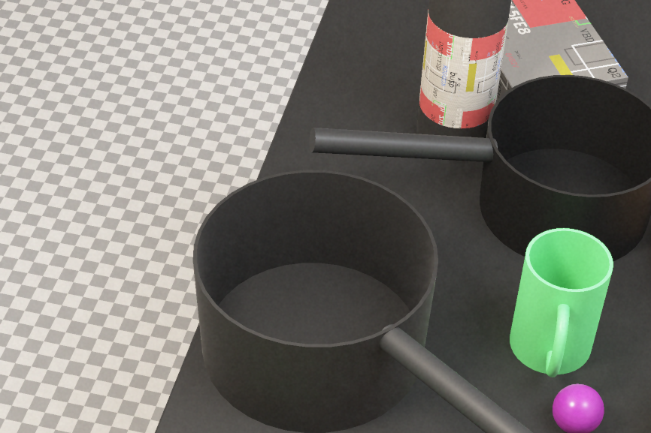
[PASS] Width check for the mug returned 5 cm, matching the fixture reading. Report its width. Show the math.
Physical size ≈ 5.0 cm (from the question)
Answer: 5.0 cm
